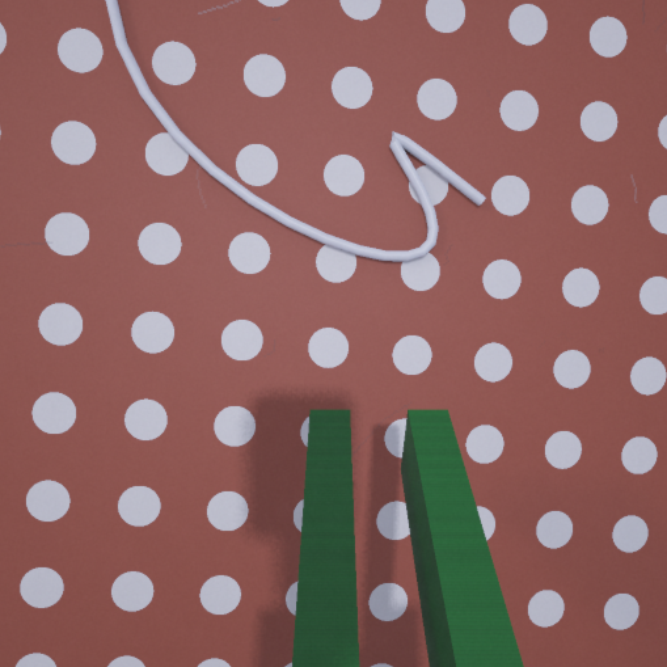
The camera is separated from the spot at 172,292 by 16 cm.
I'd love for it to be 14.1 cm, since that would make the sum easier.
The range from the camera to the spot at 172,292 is 16 cm.
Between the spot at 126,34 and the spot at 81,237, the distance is 7 cm.
